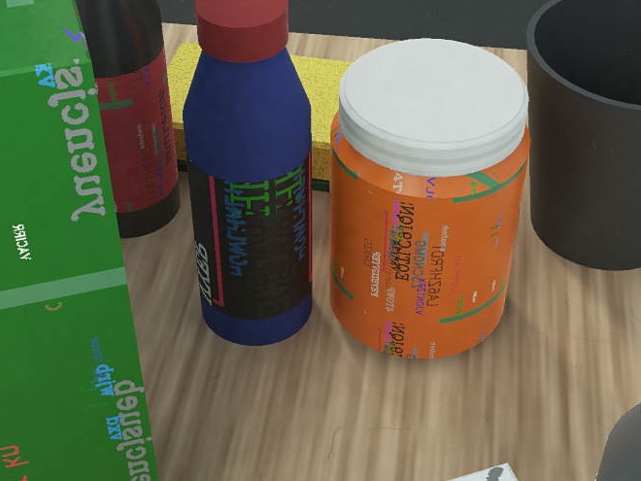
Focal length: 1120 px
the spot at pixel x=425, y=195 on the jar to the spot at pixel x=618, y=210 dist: 108 mm
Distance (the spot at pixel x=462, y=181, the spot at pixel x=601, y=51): 141 mm
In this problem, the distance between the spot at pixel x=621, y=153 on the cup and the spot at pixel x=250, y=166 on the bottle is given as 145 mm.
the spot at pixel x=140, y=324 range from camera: 457 mm
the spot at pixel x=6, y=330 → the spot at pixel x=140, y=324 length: 183 mm
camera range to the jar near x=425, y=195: 380 mm
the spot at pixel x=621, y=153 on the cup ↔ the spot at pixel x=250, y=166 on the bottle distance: 145 mm
